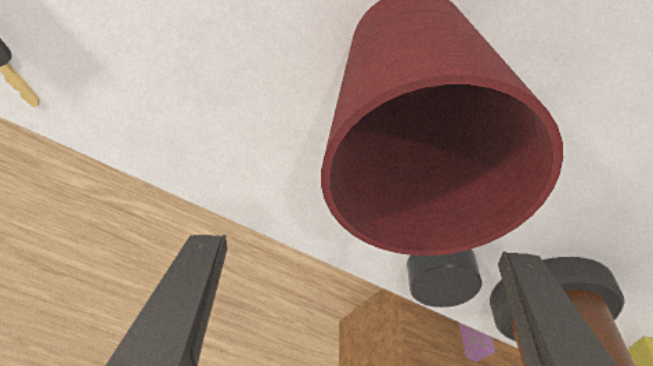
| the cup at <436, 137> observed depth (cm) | 22.7 |
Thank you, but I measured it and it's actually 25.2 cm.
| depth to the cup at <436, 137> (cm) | 25.2 |
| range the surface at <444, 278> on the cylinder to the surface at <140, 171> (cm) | 22.8 |
